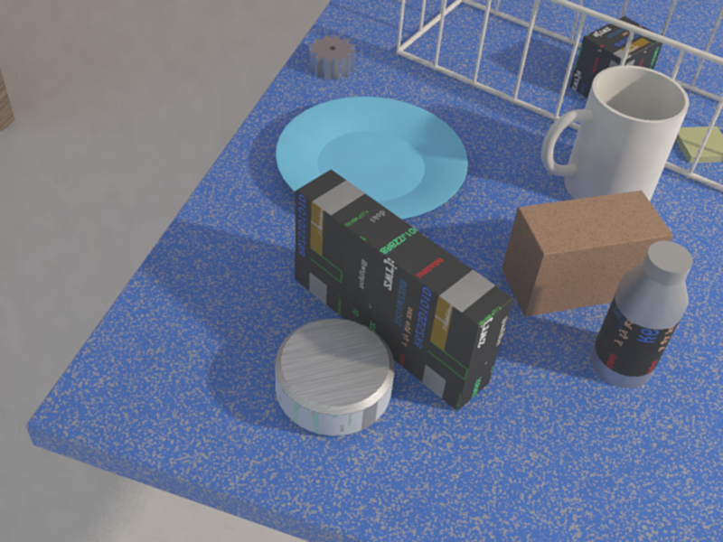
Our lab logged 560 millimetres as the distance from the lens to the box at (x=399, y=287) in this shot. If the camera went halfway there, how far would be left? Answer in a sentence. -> That comes to 280 millimetres.
